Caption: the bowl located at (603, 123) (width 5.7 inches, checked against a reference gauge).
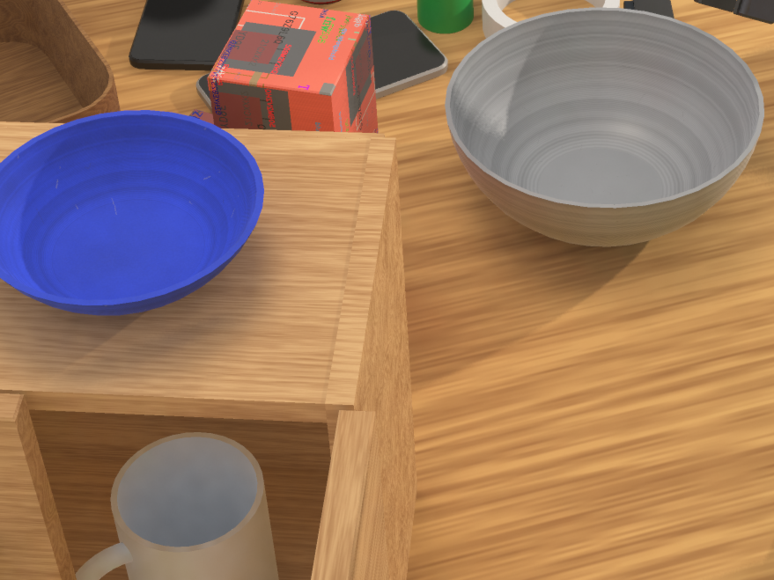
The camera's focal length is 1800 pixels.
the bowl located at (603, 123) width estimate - 5.7 inches
